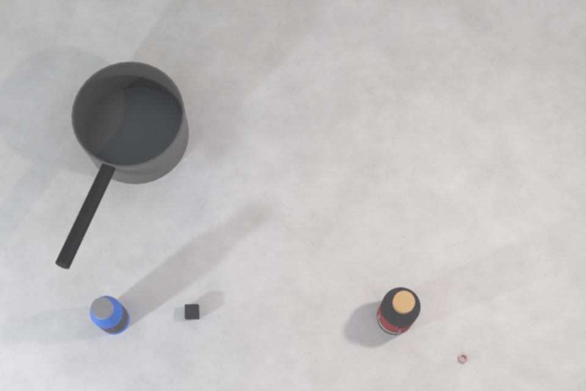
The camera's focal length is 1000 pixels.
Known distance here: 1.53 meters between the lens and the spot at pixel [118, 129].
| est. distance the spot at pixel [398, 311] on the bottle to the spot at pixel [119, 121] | 0.52 meters. |
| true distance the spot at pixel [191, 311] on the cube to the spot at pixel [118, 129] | 0.31 meters. |
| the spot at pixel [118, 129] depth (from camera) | 1.53 meters. |
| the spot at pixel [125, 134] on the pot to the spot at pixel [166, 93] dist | 0.09 meters. |
